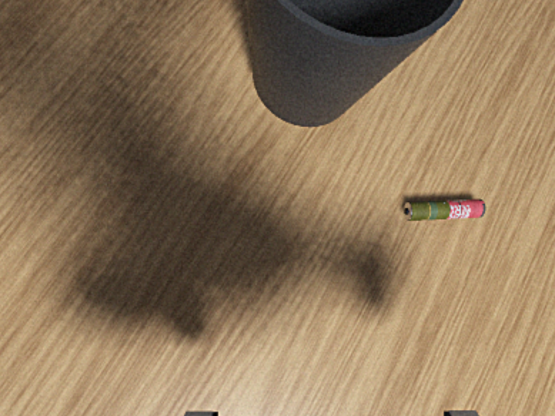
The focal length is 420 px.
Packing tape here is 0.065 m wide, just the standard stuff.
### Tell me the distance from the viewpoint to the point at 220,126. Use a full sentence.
Along the camera's viewing axis, the point at 220,126 is 0.222 m out.

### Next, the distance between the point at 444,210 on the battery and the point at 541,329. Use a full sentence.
A string stretched from the point at 444,210 on the battery to the point at 541,329 would measure 0.089 m.

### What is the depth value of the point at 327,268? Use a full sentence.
The camera sees the point at 327,268 at a depth of 0.214 m.

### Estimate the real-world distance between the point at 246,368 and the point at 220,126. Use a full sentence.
The straight-line distance between the point at 246,368 and the point at 220,126 is 0.122 m.

